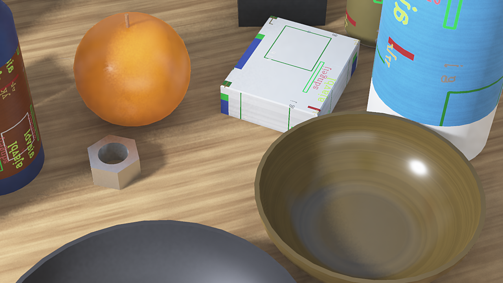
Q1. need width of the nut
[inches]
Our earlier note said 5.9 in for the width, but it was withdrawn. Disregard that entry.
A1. 1.3 in

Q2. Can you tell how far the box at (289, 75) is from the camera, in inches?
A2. 23.9 in

